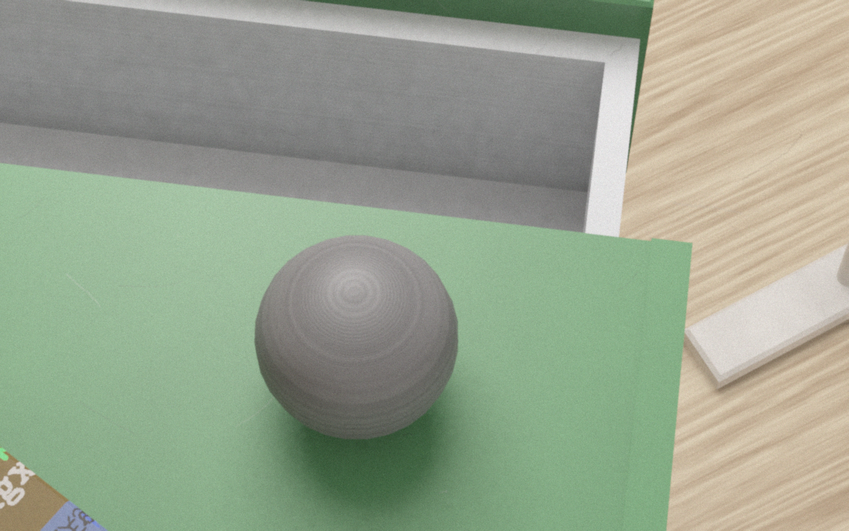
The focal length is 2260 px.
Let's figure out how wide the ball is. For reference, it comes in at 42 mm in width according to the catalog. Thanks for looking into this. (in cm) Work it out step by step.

True size = 4.2 cm, as given
So the width is 4.2 cm.
